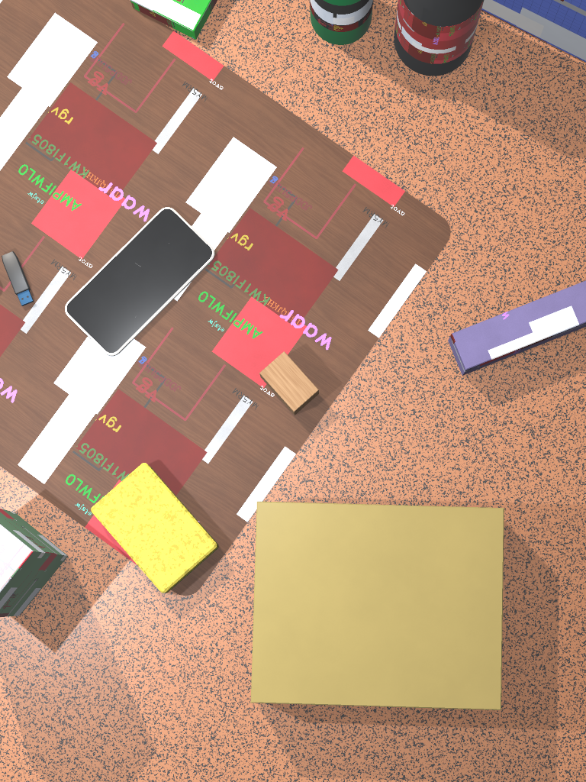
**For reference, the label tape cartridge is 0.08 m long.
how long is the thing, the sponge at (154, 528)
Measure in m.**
0.1 m

